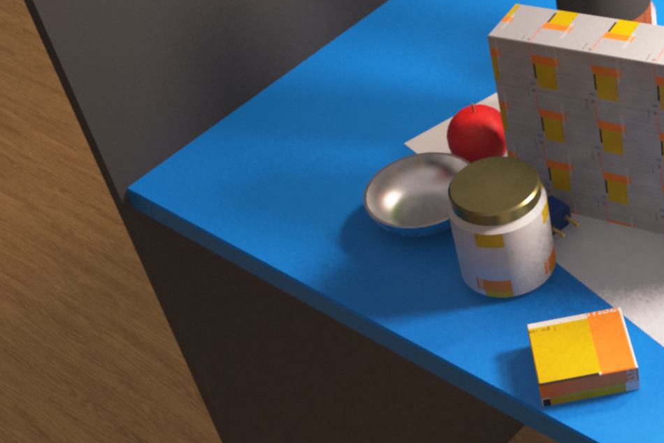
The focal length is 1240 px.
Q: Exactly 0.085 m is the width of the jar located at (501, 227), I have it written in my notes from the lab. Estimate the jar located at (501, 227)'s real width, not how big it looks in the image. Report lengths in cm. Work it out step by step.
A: Physical size ≈ 8.5 cm, as given
Answer: 8.5 cm
